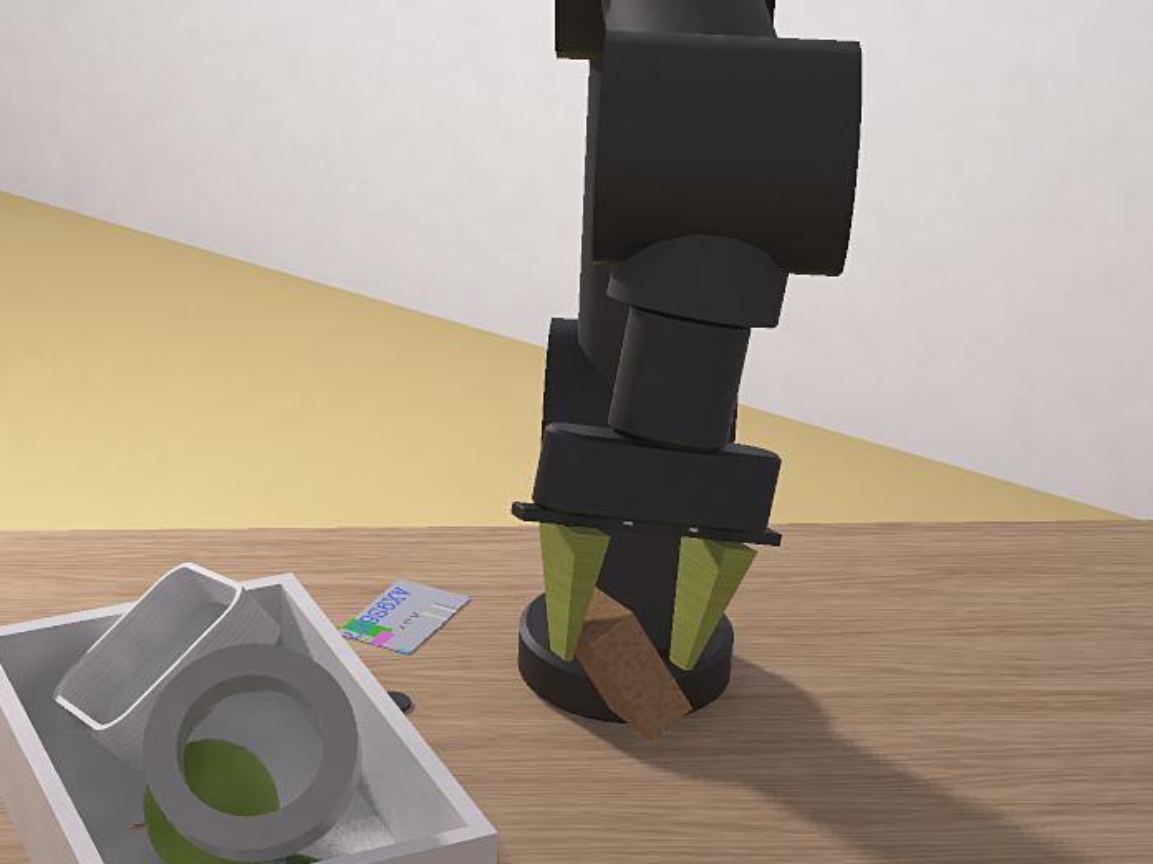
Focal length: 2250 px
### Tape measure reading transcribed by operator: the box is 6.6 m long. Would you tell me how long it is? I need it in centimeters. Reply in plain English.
6.6 m can't be right. It looks like about 6.6 cm.

